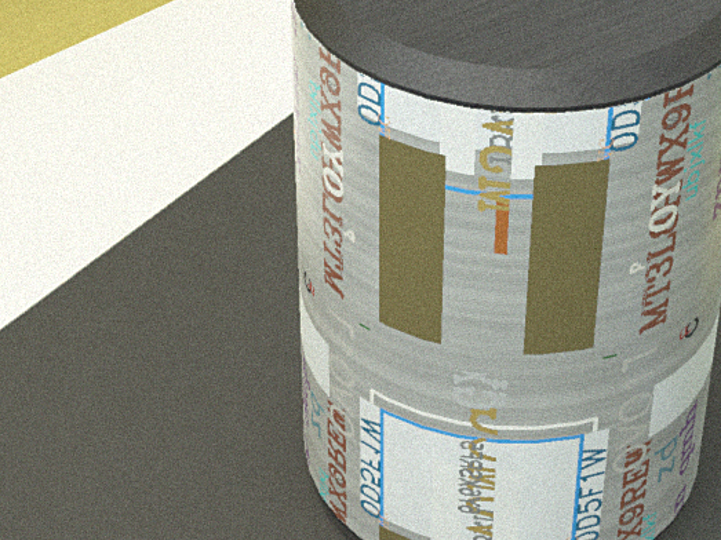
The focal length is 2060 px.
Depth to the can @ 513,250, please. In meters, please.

0.314

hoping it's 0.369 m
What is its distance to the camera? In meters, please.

0.314

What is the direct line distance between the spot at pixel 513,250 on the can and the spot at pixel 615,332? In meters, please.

0.026

